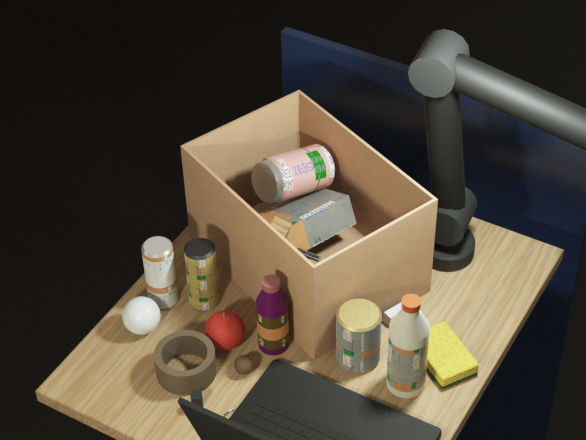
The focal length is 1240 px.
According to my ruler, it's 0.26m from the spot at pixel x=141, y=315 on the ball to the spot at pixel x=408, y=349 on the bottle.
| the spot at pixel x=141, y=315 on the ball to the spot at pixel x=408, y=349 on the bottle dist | 0.26m |
